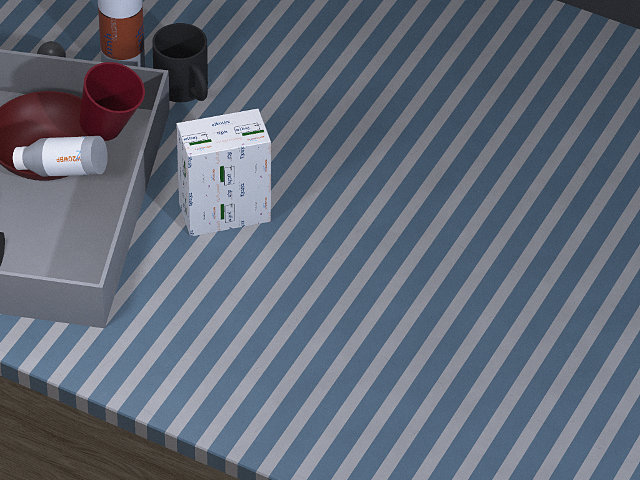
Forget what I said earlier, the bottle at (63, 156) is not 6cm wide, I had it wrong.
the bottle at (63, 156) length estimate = 12cm
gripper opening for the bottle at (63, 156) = 5cm
